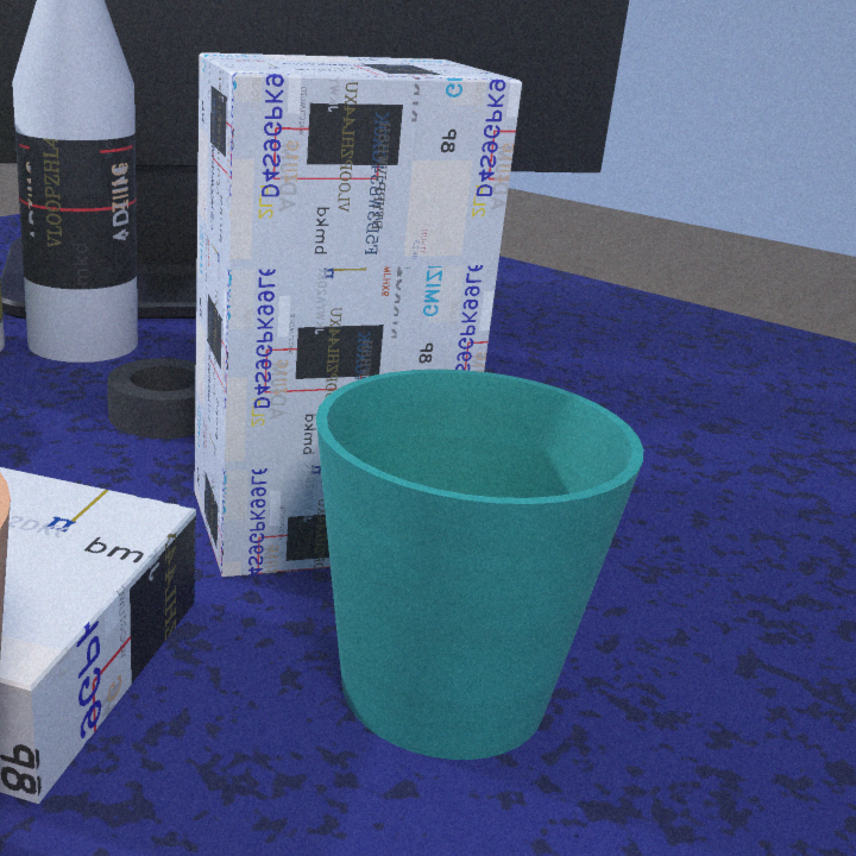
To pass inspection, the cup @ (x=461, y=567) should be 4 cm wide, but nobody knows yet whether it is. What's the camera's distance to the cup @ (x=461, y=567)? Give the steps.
Actual size ≈ 7.3 cm
Edge pixels: (324, 506), (584, 608)
Apparent size = √((584 − 324)² + (608 − 506)²) = 279 px
Focal length ≈ 1050 px
Depth = focal length × actual size ÷ apparent size = 1050 × 7.3 ÷ 279 = 27.5 cm
